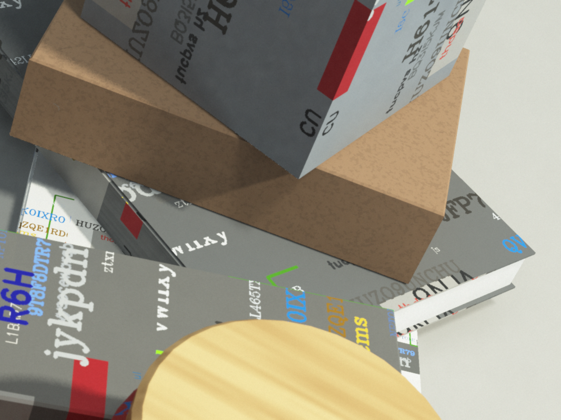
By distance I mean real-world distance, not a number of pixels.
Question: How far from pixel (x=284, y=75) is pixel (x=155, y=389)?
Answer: ~19.6 cm

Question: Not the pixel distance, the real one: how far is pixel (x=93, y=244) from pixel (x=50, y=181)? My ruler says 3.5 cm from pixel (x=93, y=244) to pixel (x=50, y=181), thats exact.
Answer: 3.5 cm

